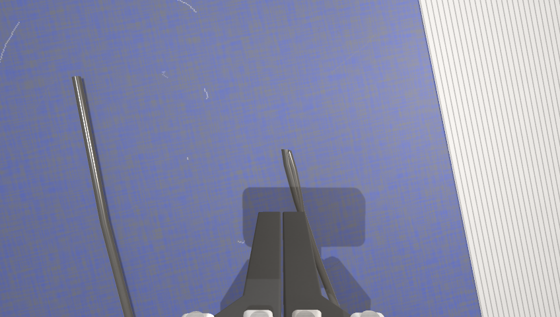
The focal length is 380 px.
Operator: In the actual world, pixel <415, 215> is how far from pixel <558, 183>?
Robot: ~979 mm
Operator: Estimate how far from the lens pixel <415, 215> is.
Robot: ~229 mm
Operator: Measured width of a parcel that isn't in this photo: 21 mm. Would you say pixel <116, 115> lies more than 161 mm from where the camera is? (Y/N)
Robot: Y
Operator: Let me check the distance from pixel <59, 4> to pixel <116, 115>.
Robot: ~67 mm
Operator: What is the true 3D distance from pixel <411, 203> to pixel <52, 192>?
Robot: ~206 mm
